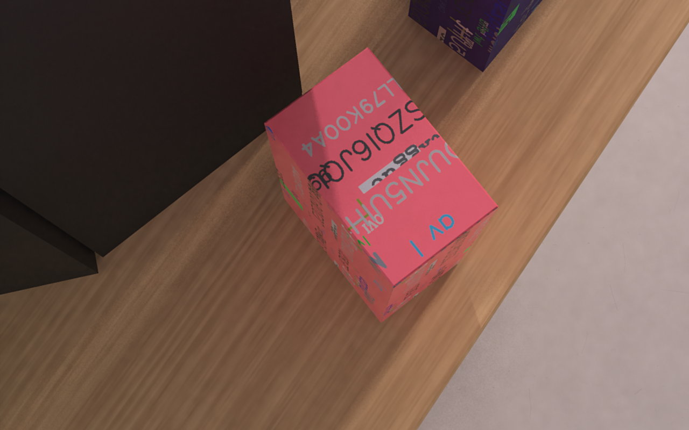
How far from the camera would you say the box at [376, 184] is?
Approx. 18.5 inches.
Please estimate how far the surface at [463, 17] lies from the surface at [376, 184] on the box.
Approx. 7 inches.
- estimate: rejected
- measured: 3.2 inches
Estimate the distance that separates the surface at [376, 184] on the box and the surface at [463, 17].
3.2 inches.
